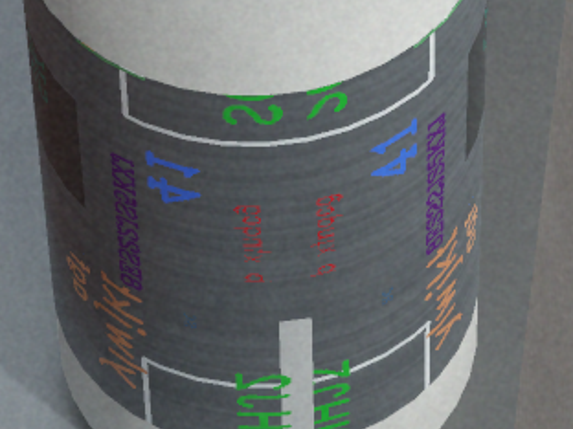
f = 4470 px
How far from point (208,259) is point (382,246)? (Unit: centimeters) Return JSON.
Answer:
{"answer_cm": 2.5}
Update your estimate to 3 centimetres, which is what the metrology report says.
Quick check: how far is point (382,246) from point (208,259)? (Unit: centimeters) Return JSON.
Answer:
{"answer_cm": 3}
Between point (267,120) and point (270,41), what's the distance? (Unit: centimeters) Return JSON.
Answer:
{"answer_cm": 2}
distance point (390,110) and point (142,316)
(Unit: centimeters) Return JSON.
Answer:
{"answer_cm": 7.1}
